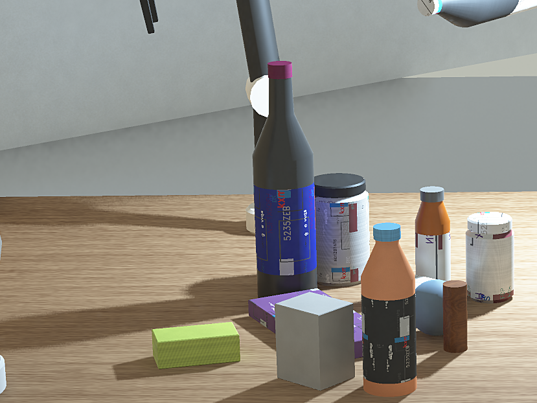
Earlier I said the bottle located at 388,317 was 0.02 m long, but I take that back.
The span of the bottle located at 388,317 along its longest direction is 0.19 m.
